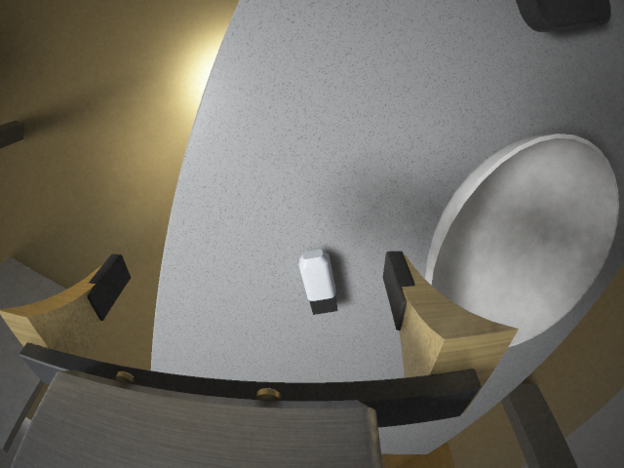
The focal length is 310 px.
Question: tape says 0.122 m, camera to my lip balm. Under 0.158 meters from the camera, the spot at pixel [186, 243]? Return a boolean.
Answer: false

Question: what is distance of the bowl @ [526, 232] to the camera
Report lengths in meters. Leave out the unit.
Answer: 0.241

